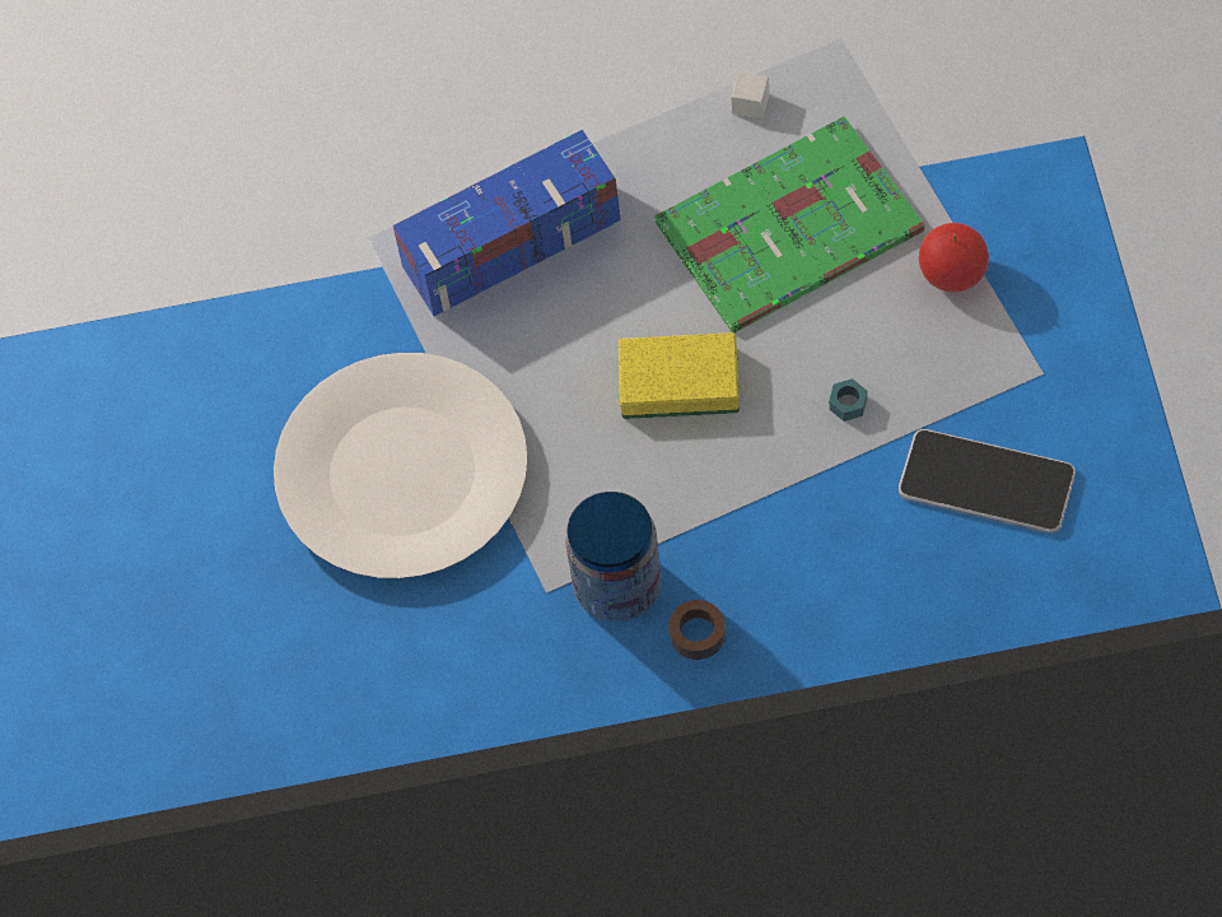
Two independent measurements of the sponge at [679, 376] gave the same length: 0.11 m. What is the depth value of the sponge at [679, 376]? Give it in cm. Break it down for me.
True size = 11.0 cm, as given
Opposite edges: (619, 378), (737, 372)
Size in pixels = sqrt((737 - 619)**2 + (378 - 372)**2) = 118 px
Focal length ~ 3510 px
Depth = focal length * true size / size in pixels = 3510 * 11.0 / 118 = 327.2 cm
